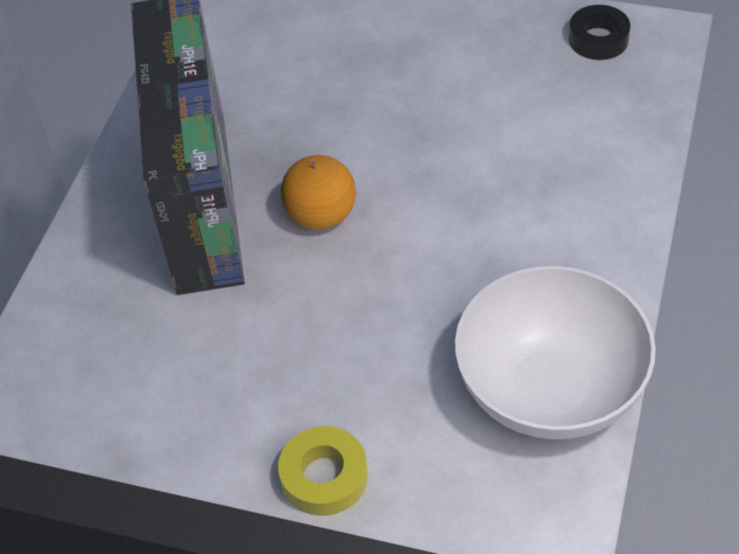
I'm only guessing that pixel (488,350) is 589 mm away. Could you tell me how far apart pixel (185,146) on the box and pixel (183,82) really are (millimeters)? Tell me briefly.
~70 mm
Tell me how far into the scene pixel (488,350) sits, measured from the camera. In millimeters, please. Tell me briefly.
Roughly 1043 mm from the viewpoint.
